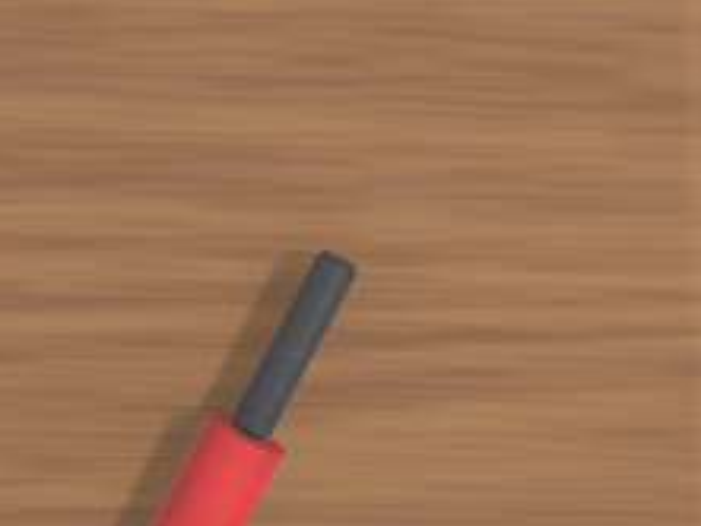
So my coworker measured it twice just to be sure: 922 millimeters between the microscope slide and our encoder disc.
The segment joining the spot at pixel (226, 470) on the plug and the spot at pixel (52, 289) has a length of 23 millimeters.
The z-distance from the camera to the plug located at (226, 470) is 123 millimeters.
